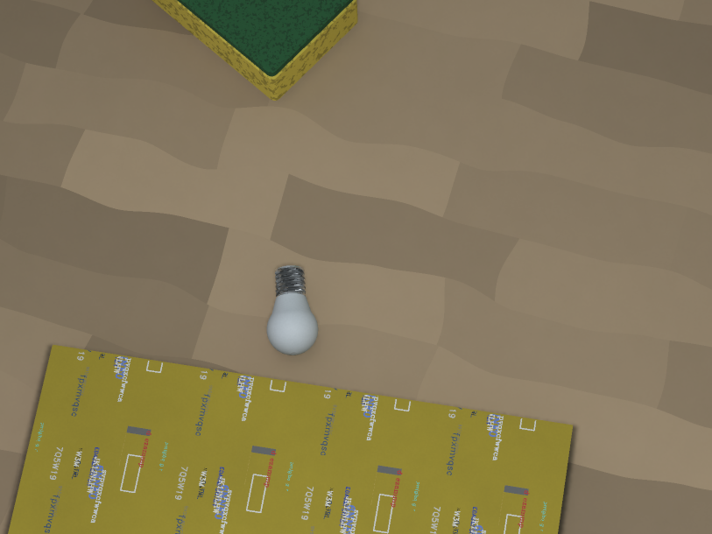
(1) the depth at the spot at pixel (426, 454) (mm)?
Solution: approximately 943 mm
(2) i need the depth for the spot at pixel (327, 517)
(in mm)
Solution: approximately 934 mm
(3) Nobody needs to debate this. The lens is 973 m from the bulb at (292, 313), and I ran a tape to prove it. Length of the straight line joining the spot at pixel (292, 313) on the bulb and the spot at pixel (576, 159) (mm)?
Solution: approximately 159 mm
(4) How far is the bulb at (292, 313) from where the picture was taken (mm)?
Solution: 973 m can't be right. It looks like about 973 mm.
